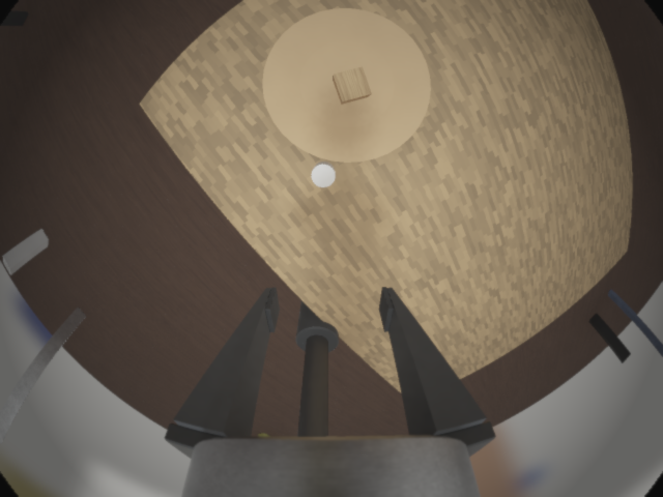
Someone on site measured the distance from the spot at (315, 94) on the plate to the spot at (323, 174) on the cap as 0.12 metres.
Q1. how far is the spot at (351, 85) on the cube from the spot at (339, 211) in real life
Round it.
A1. It comes to 0.2 metres.

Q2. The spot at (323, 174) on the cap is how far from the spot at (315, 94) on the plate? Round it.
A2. I'll go with the given 0.12 metres.

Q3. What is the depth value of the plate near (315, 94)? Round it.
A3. The camera is 0.31 metres from the plate near (315, 94).

